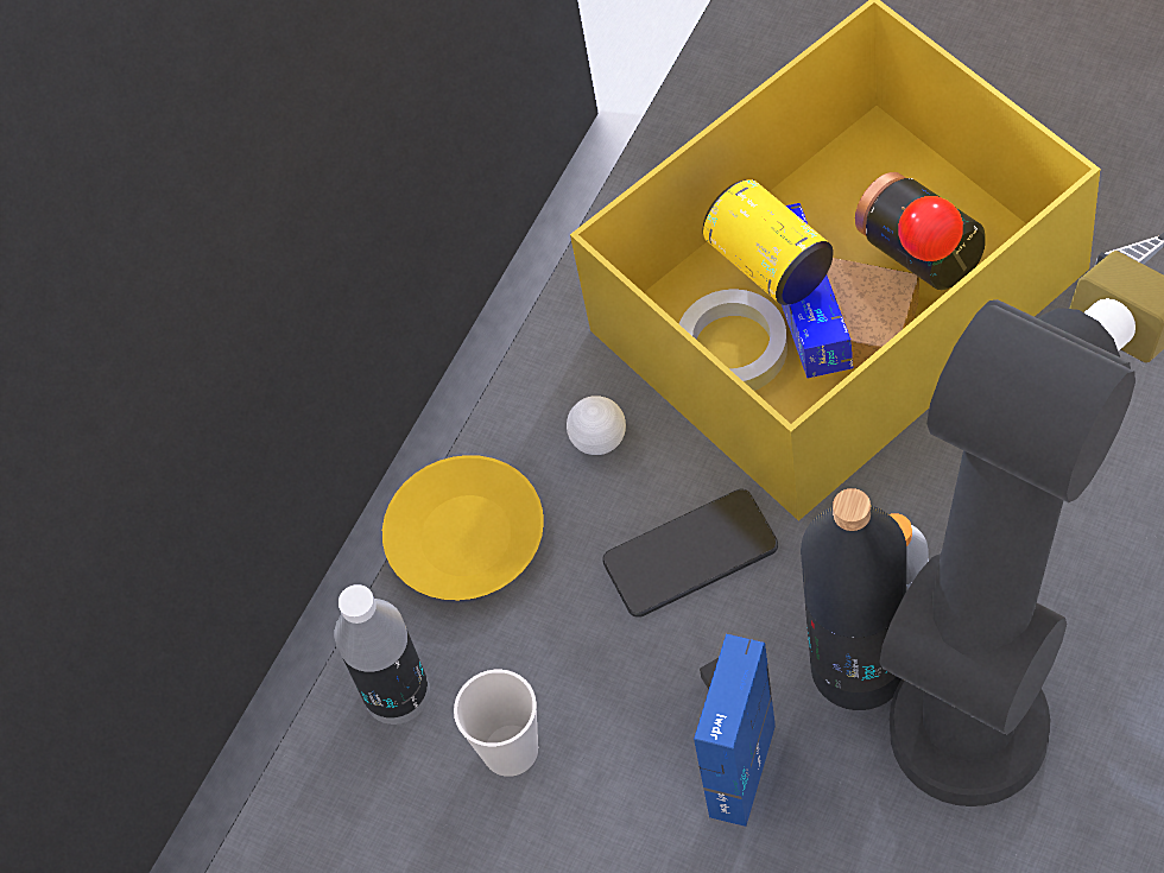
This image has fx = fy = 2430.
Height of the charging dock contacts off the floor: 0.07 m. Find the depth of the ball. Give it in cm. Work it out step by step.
Real size: about 5.5 cm
Edges: (567, 425), (625, 425)
Apparent size = 625 - 567 = 58 px
Depth = focal length * real size / apparent size = 2430 * 5.5 / 58 = 230.4 cm
